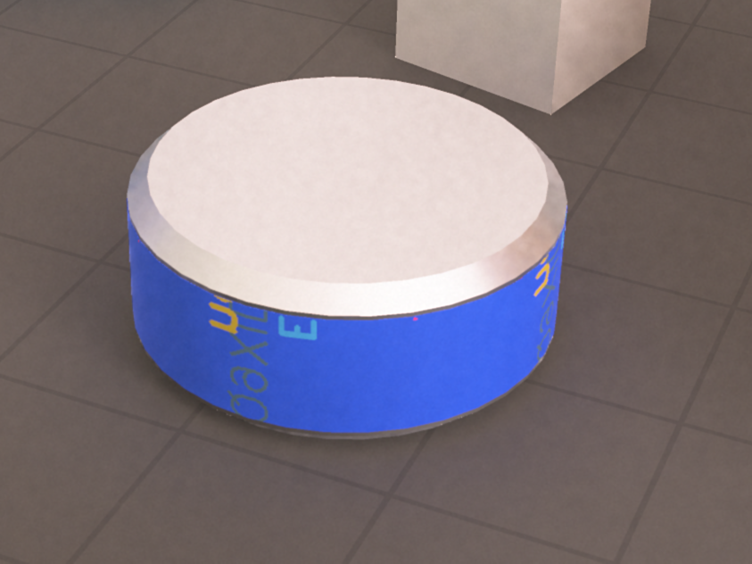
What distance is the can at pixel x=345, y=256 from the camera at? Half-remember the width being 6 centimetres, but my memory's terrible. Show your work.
Physical size ≈ 8.2 cm
Edges: (129, 257), (561, 257)
Size in pixels = 561 − 129 = 432 px
Focal length ≈ 1790 px
Distance from the camera = focal length × physical size / size in pixels = 1790 × 8.2 / 432 = 34.0 cm
